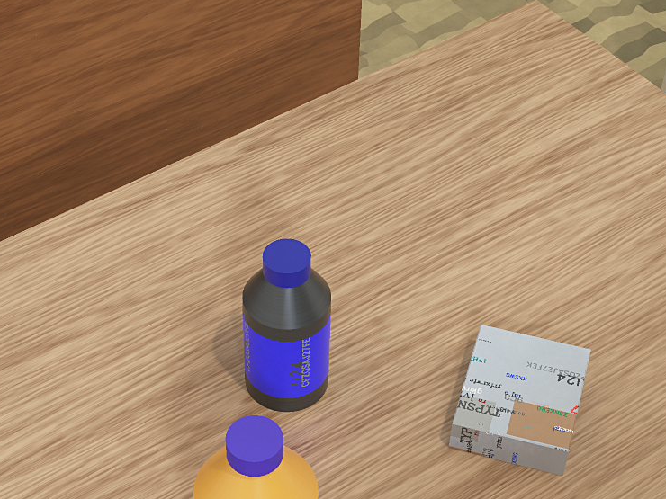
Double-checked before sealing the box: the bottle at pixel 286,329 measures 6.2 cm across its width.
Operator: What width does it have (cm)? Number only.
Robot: 6.2
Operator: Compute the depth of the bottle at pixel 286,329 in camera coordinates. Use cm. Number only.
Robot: 99.8
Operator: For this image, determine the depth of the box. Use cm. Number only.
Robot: 103.5
